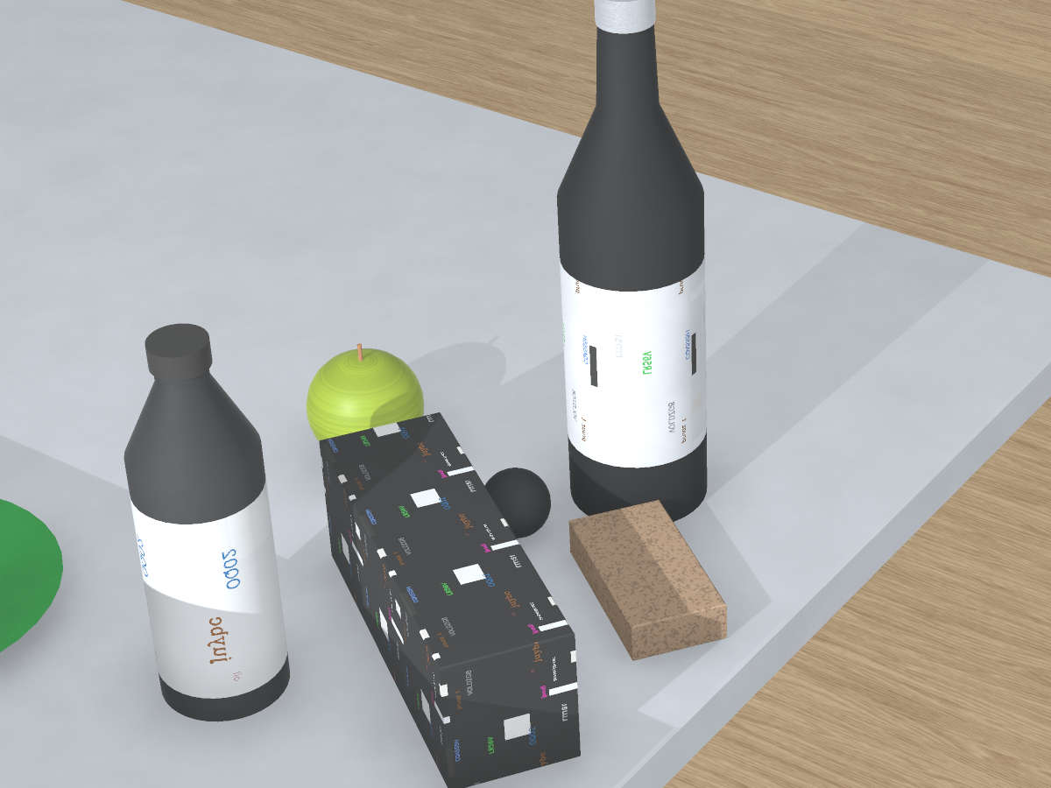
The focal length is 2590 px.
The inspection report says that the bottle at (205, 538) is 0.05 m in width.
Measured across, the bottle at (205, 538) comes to 0.05 m.
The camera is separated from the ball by 1.07 m.
